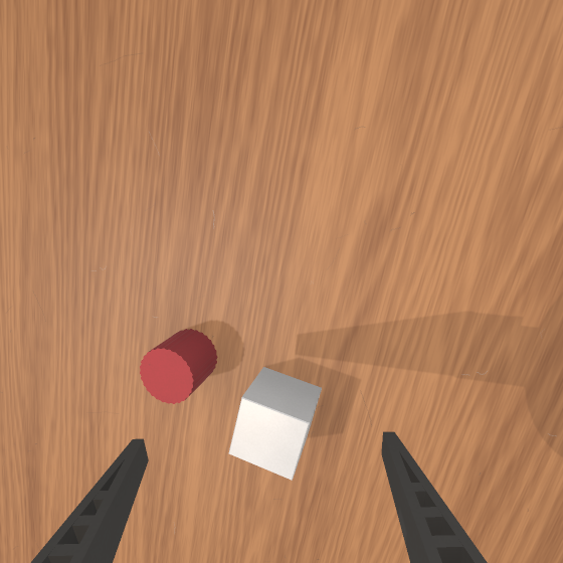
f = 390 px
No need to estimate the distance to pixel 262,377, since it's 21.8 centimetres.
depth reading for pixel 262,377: 21.8 centimetres.
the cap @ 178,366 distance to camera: 20.9 centimetres.
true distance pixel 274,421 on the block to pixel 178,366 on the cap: 6 centimetres.
